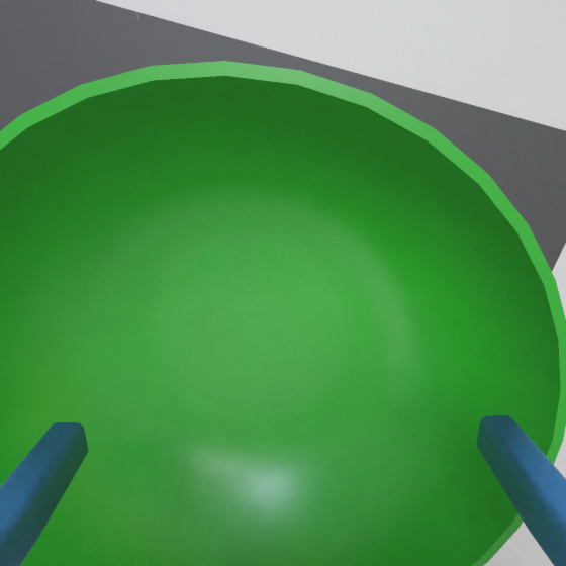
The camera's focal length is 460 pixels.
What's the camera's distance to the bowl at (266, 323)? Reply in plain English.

The camera is 192 millimeters from the bowl at (266, 323).

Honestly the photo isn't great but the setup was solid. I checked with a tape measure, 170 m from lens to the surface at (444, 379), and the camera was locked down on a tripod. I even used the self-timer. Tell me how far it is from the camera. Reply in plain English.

That 170 m doesn't fit this picture. I'd estimate 173 millimeters.

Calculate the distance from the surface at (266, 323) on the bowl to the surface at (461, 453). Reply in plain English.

88 millimeters or so.

